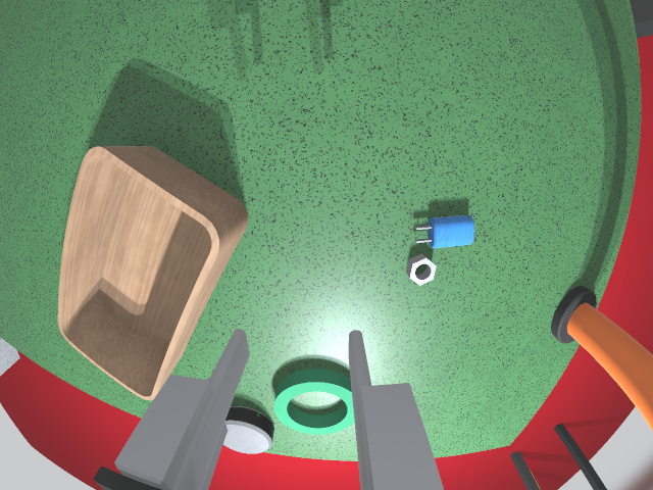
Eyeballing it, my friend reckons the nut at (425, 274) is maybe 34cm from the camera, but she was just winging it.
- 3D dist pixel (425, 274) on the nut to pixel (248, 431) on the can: 30.2cm
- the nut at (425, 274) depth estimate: 27.6cm
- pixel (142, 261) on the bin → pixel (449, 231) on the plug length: 32.6cm
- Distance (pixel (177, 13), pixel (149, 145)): 14.8cm
